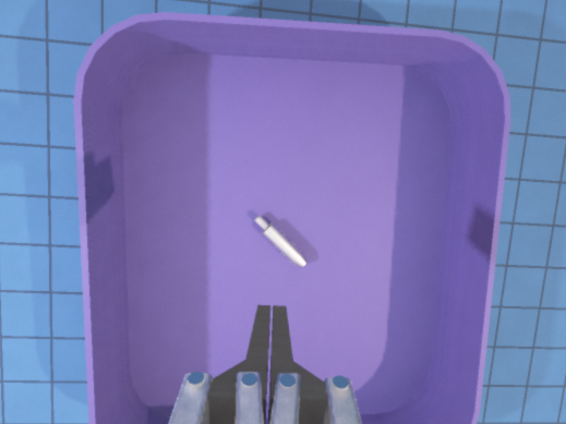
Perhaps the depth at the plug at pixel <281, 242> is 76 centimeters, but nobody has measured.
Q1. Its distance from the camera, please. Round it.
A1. 26 centimeters

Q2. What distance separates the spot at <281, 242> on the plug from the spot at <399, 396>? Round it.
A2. 17 centimeters

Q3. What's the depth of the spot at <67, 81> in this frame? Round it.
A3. 24 centimeters

